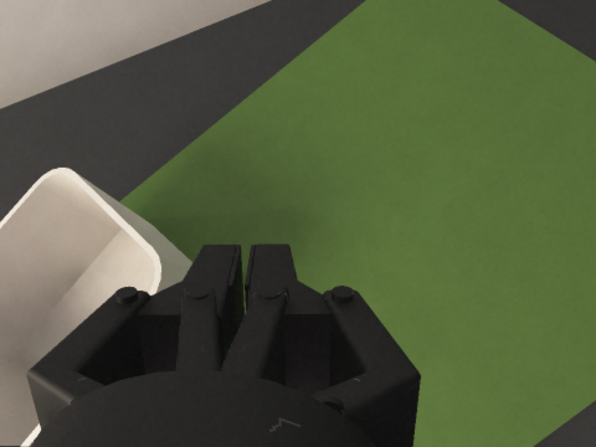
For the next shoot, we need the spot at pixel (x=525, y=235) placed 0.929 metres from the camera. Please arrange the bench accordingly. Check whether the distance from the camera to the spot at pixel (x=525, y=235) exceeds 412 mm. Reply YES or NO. NO
